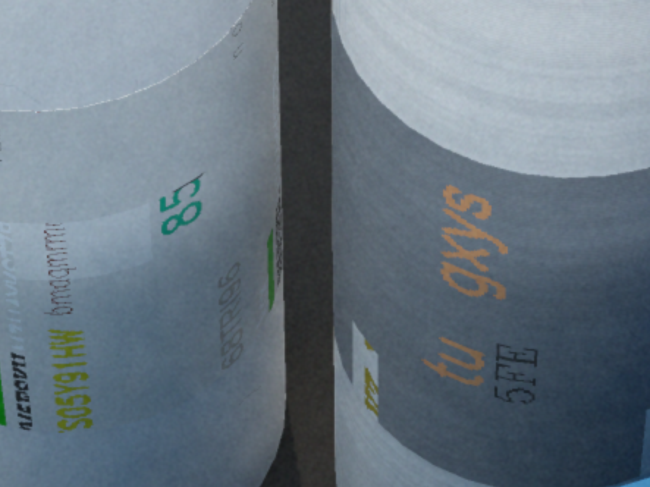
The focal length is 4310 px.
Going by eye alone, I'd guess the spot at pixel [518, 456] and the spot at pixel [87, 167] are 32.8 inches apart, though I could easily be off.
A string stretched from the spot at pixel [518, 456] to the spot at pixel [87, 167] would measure 3.1 inches.
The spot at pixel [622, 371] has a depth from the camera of 22.5 inches.
